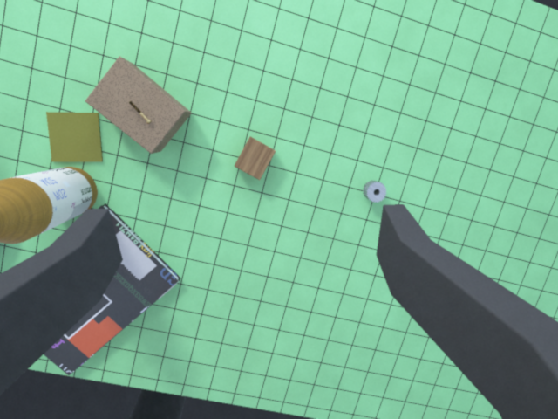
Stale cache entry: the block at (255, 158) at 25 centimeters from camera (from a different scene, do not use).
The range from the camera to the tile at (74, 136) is 41 centimeters.
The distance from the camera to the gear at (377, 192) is 44 centimeters.
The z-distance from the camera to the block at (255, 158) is 41 centimeters.
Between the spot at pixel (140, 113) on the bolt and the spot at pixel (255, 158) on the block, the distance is 12 centimeters.
